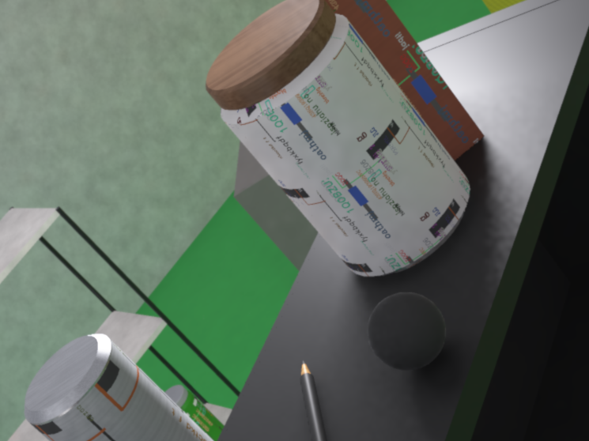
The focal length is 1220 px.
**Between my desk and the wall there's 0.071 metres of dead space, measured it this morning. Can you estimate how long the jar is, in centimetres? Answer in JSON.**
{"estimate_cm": 16.5}

